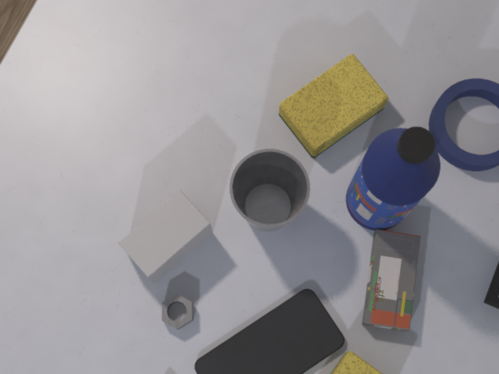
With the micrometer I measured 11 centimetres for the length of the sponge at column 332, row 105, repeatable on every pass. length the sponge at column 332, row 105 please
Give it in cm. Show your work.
Real size ~ 11.0 cm (from the question)
No estimate is needed, so the answer is 11.0 cm.
